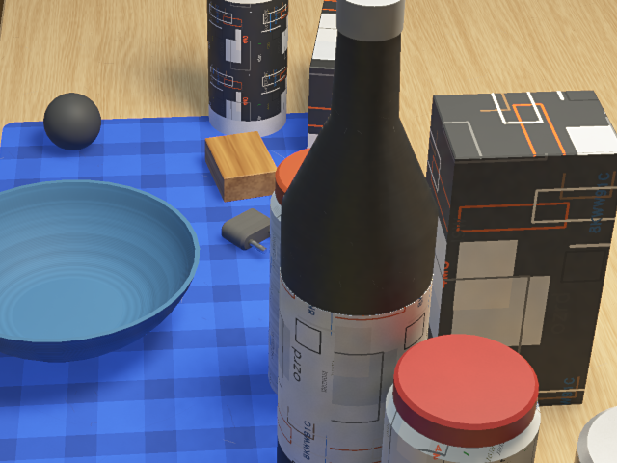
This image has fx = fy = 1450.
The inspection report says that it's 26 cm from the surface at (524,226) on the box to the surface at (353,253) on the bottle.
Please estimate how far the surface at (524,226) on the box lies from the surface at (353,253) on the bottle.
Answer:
Measured point to point, the surface at (524,226) on the box and the surface at (353,253) on the bottle are 26 cm apart.
